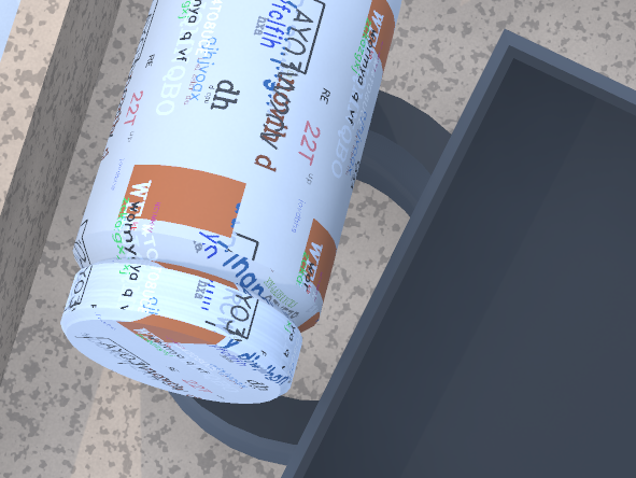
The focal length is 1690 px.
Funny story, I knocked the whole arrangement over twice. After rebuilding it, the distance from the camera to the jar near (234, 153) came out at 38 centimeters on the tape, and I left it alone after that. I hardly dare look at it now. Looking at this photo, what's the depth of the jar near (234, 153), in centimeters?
38 cm

